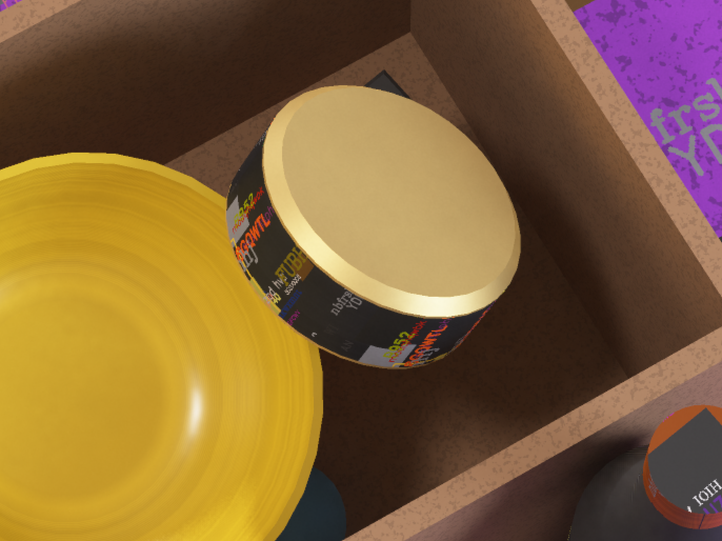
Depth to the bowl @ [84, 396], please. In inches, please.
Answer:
Approx. 39.1 in.
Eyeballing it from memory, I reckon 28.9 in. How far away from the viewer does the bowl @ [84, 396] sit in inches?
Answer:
Approx. 39.1 in.
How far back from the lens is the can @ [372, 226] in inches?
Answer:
Approx. 37.3 in.
